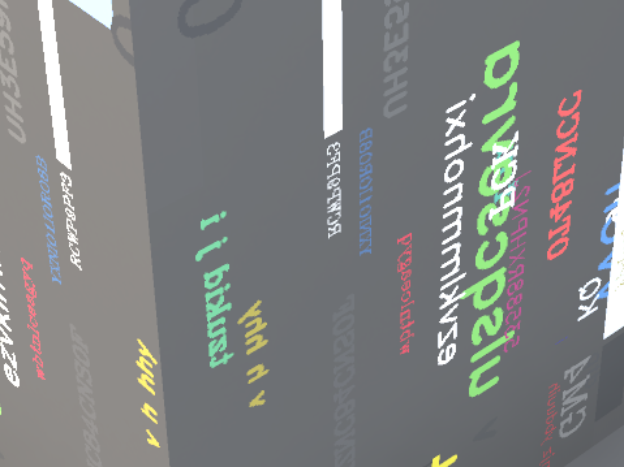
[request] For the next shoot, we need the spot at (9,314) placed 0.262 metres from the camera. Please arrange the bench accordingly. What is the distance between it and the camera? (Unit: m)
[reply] 0.235
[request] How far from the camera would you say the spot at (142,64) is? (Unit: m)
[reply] 0.184
